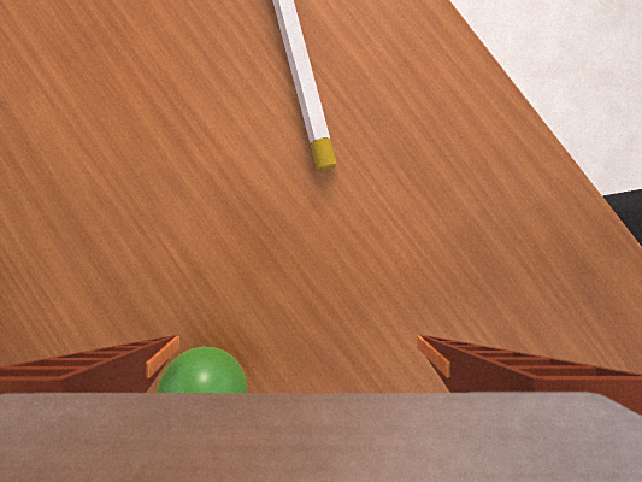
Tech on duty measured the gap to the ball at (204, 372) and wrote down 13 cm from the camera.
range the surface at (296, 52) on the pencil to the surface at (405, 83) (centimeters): 4.6
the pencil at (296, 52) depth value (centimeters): 15.2
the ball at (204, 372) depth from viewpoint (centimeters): 13
